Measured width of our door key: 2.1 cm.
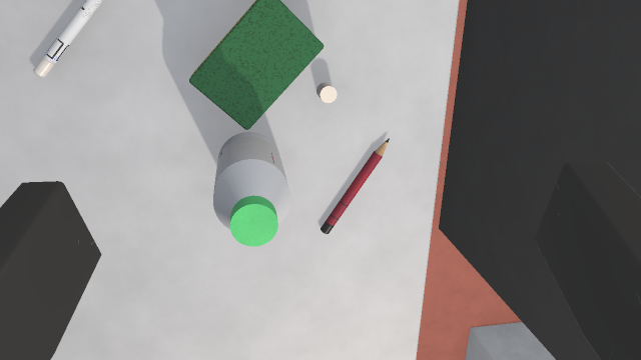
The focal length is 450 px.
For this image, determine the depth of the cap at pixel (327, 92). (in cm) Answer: It's roughly 36.5 cm from the lens.
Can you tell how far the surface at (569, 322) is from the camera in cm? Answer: Looks like 74.8 cm.
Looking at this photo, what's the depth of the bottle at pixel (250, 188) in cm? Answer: The depth is 29.3 cm.
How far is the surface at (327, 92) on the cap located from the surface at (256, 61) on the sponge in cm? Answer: Close to 6.4 cm.
